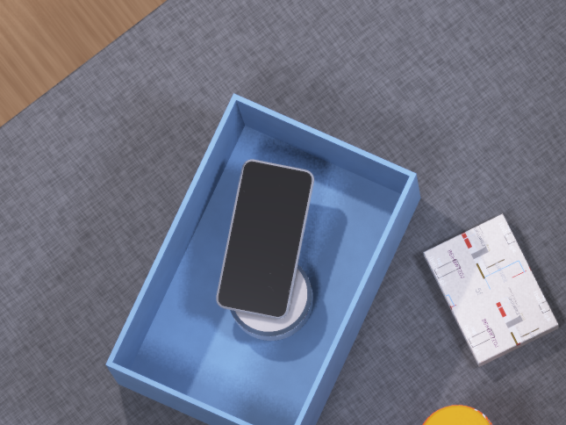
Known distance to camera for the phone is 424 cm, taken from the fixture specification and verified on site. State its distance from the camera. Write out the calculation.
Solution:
Distance ≈ 424.0 cm, as given
There's nothing to calculate: the depth is 424.0 cm.
